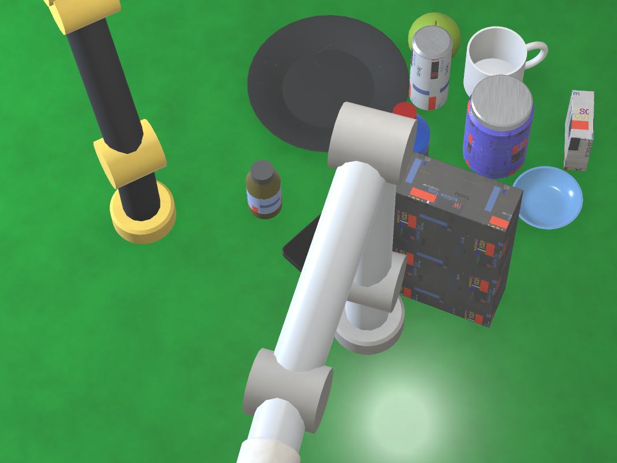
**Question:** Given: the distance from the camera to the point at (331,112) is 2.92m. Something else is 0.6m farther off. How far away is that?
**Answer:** 3.52m.

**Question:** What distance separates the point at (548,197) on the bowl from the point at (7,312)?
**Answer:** 0.91m.

